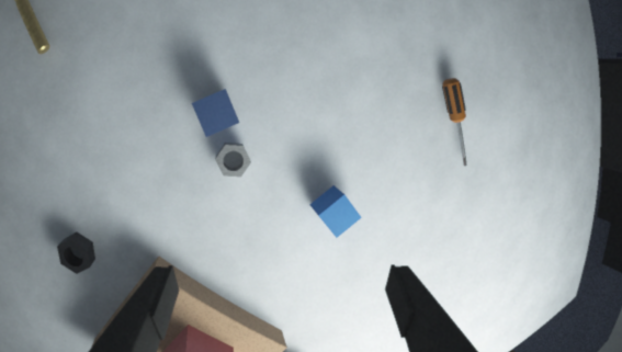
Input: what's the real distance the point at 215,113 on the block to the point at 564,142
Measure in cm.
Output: approximately 48.3 cm
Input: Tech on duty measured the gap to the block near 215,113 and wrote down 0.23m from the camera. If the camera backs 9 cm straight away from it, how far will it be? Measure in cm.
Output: 32 cm
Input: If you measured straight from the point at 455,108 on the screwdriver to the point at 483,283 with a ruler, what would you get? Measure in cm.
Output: approximately 26.2 cm
